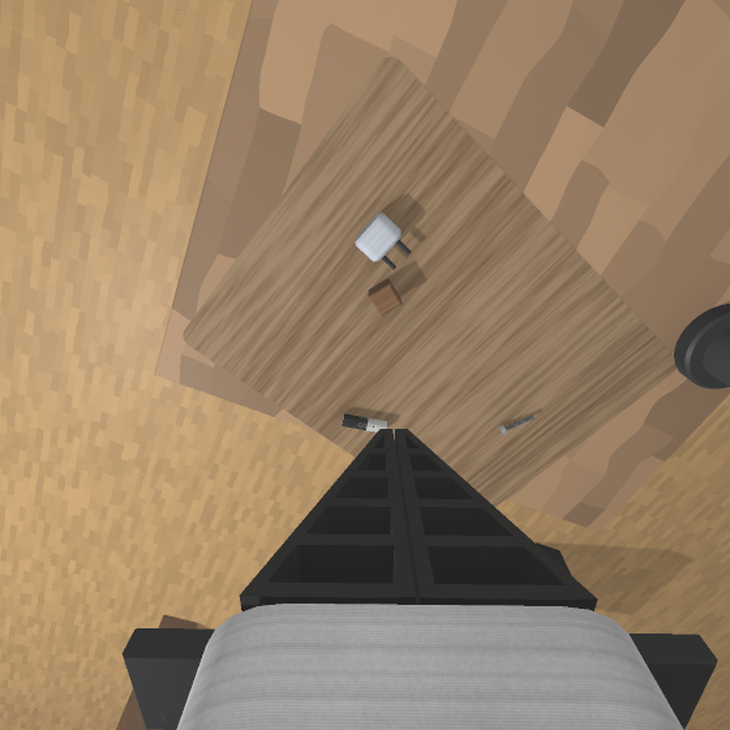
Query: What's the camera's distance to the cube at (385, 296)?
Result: 406 mm, roughly.
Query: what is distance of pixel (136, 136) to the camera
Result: Maybe 1061 mm.
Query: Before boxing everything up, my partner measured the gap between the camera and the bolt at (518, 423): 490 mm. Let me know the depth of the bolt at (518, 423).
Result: 490 mm.
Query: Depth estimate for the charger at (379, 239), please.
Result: It's 380 mm away.
